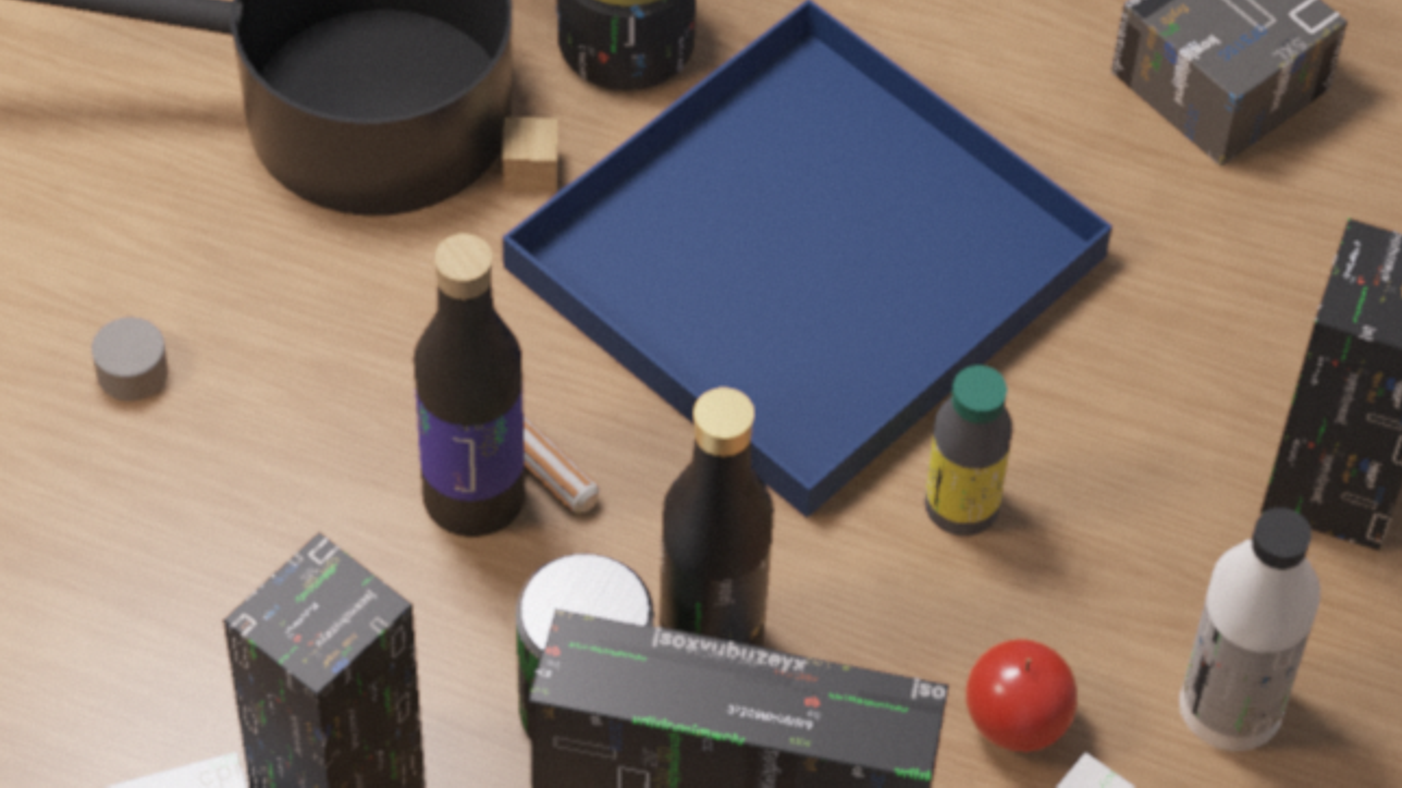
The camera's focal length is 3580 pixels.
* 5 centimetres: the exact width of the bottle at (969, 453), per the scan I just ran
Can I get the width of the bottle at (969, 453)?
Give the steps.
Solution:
Real size ≈ 5.0 cm (as stated)
Answer: 5.0 cm
